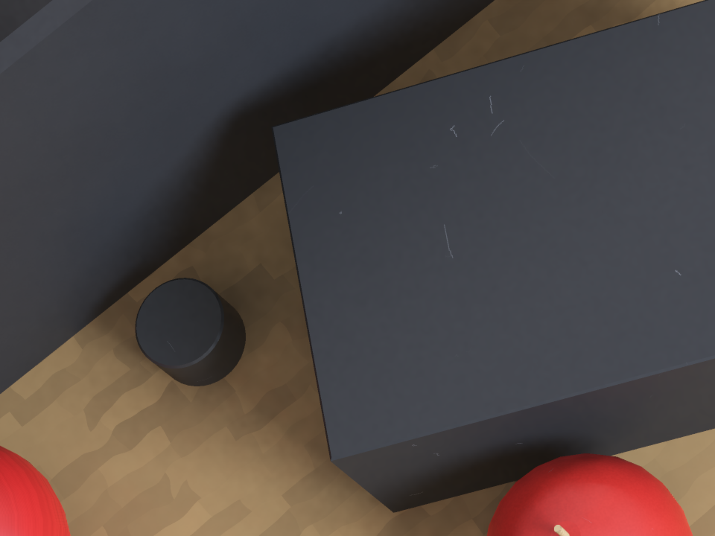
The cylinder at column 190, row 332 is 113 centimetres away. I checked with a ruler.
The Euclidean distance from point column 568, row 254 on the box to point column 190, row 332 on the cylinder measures 15.5 centimetres.
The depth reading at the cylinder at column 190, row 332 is 113 centimetres.
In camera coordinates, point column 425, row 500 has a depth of 110.5 centimetres.
